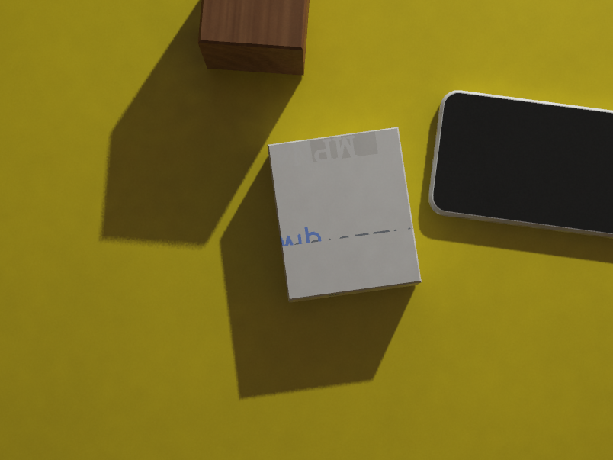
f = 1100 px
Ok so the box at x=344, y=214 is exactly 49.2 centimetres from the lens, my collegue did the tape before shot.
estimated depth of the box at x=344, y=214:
49.2 centimetres
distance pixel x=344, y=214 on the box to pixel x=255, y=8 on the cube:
9.9 centimetres
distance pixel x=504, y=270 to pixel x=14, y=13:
26.3 centimetres
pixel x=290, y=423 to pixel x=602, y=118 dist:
20.2 centimetres
